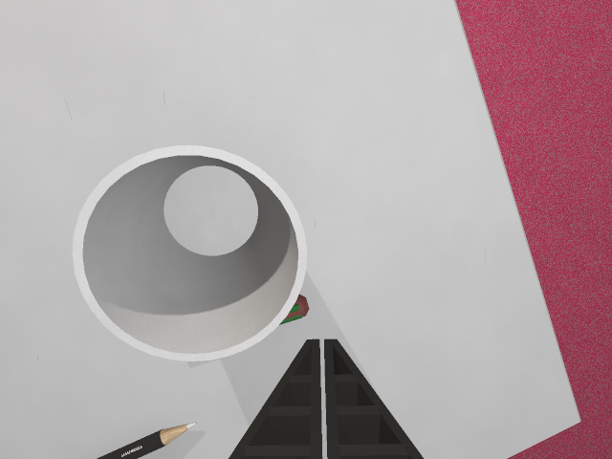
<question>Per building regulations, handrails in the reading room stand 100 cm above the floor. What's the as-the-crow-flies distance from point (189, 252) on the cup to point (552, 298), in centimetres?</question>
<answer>116.1 cm</answer>
